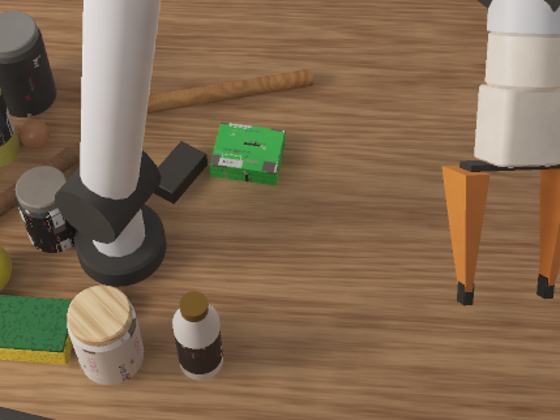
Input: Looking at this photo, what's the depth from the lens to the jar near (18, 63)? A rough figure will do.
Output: 1.21 metres
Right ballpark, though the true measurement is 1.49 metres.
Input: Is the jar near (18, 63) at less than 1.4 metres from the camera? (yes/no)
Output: No
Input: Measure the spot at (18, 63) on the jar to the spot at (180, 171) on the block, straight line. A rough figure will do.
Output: 0.32 metres
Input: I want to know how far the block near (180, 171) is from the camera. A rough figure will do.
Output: 1.5 metres
